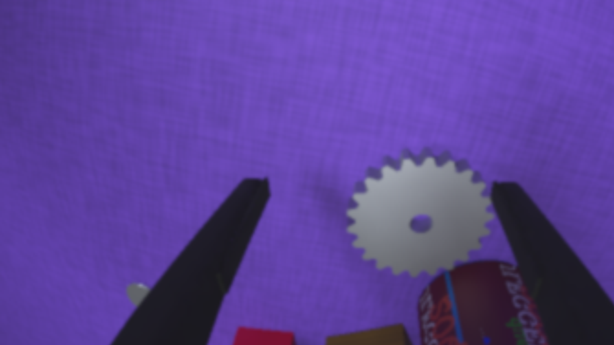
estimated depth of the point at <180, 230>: 16.6 cm
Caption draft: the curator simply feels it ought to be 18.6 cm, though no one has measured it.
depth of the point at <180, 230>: 16.6 cm
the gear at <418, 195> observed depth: 12.8 cm
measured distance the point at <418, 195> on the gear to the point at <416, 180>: 0.6 cm
